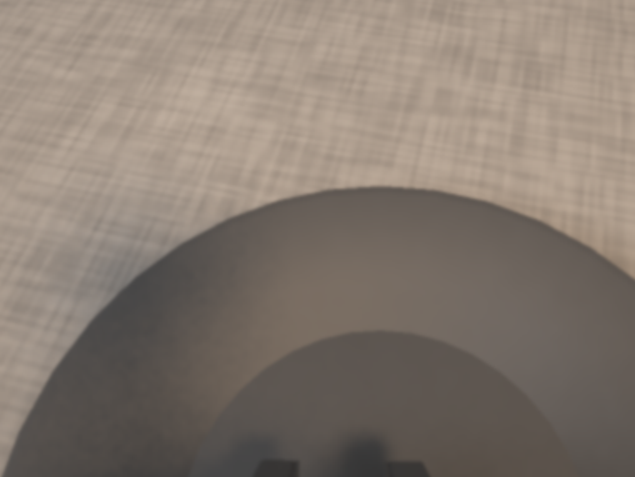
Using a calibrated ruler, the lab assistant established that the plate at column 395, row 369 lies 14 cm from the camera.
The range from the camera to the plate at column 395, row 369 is 14 cm.
